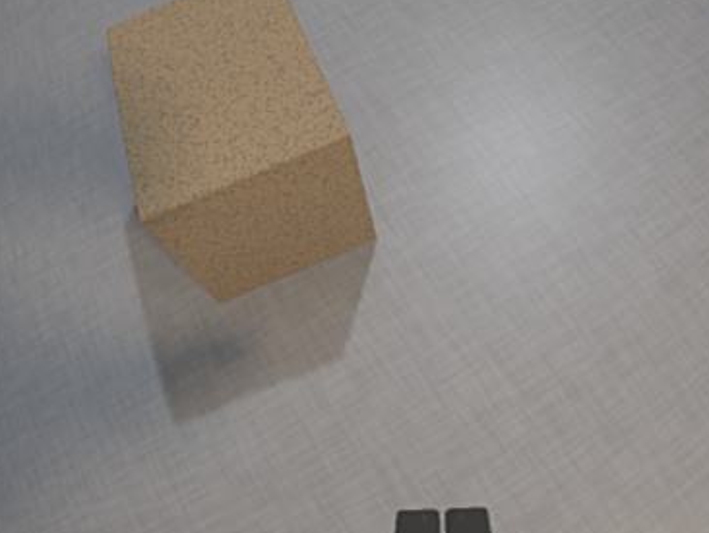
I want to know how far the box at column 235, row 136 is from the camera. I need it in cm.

About 19.7 cm.

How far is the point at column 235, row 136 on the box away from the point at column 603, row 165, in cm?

About 15.8 cm.

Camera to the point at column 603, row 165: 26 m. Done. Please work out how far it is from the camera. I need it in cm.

About 26.1 cm, going by the photo. Is 26 m a typo?

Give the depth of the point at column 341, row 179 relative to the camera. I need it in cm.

About 21.2 cm.

